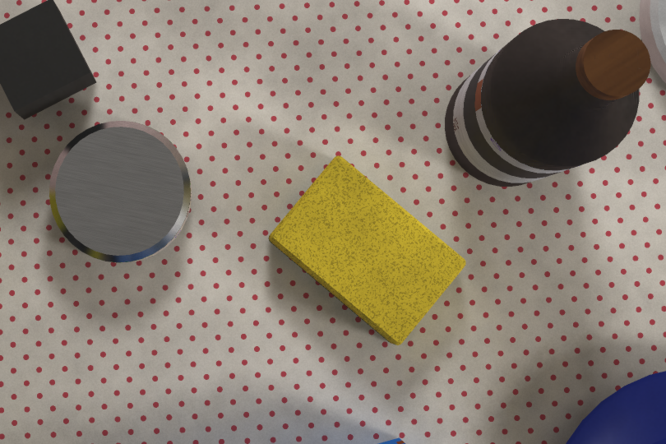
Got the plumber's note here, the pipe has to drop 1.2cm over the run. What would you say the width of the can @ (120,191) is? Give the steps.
Depth ≈ 101.3 cm
Edge pixels: (49, 191), (191, 191)
Span in pixels = 191 − 49 = 142 px
Focal length ≈ 1700 px
Actual span = depth × span in pixels / focal length = 101.3 × 142 / 1700 = 8.5 cm
